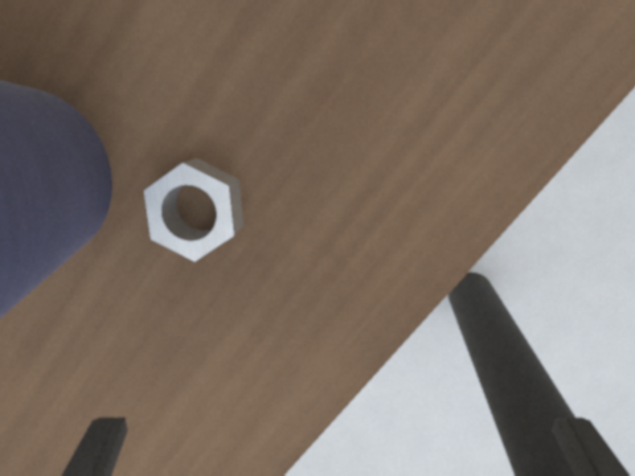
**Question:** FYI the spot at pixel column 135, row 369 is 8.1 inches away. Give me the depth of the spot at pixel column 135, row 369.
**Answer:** 8.1 inches

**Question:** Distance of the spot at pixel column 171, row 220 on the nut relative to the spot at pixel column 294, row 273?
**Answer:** 1.8 inches

